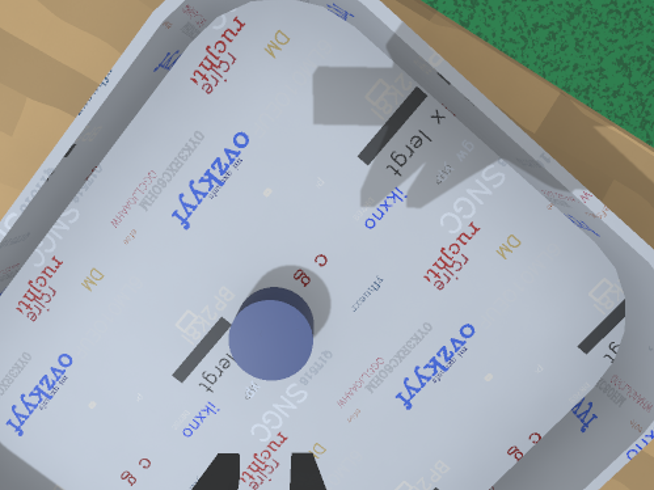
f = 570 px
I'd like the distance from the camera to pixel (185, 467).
27.4cm.

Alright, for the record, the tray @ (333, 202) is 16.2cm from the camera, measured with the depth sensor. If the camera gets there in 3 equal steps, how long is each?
5.4cm.

